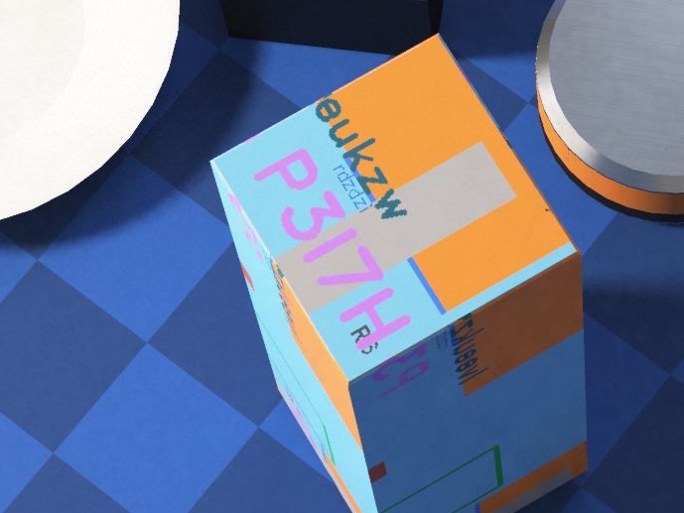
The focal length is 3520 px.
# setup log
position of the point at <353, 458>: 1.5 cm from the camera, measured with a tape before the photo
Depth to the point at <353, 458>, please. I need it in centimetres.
I think there's been a mix-up: it looks like 97 cm, not 1.5 cm.
